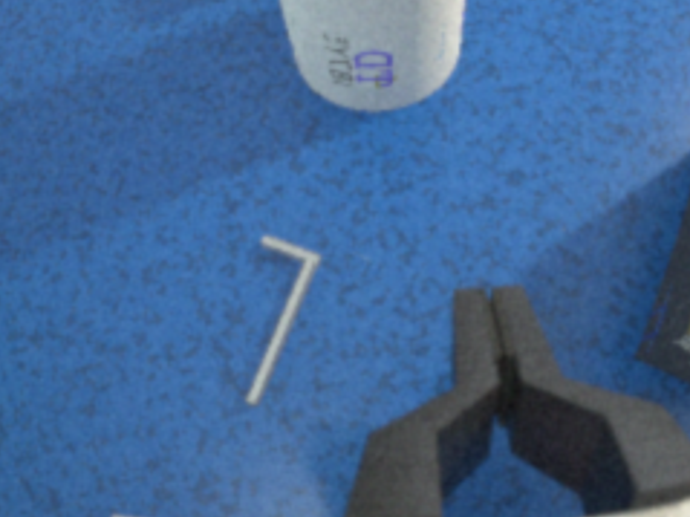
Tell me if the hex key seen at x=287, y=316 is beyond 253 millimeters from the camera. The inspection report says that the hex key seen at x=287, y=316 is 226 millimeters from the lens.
Nope
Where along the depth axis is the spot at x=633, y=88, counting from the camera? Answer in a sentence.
That's 247 millimeters.
